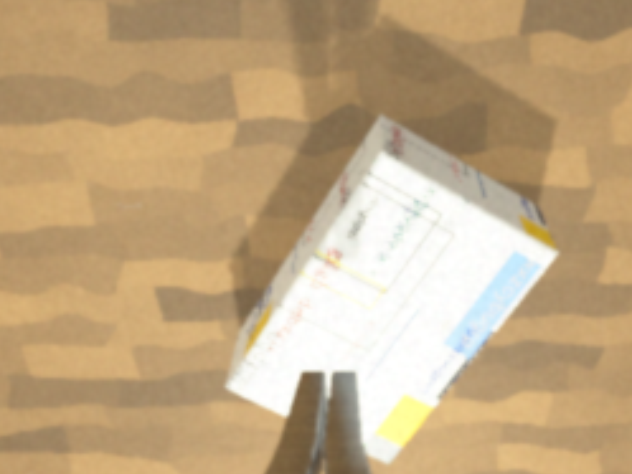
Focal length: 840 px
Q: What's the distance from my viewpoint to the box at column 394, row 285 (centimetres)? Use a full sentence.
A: Measured from the camera, the box at column 394, row 285 is 19.8 centimetres away.
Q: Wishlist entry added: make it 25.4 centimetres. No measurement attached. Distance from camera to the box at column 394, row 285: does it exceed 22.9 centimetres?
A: No
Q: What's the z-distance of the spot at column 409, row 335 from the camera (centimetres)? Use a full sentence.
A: The camera sees the spot at column 409, row 335 at a depth of 20.4 centimetres.
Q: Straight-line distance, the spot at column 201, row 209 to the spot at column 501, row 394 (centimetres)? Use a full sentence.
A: A string stretched from the spot at column 201, row 209 to the spot at column 501, row 394 would measure 10.1 centimetres.
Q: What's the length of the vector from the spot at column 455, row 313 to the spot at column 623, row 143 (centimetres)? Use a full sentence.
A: From the spot at column 455, row 313 to the spot at column 623, row 143 it is 6.1 centimetres.
